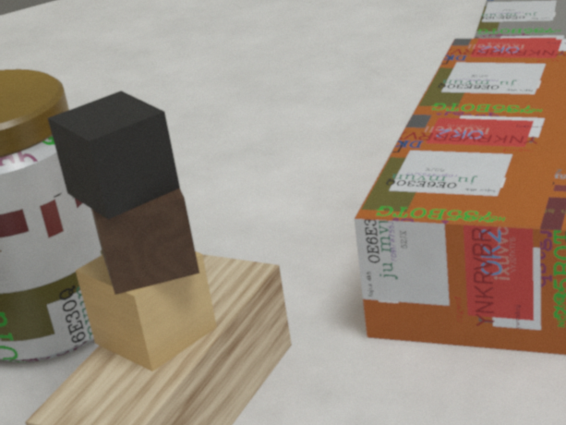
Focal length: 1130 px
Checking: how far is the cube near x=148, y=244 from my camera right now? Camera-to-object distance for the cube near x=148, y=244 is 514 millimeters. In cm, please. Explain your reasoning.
Distance from the camera ≈ 51.4 cm (given)
No estimate is needed, so the answer is 51.4 cm.
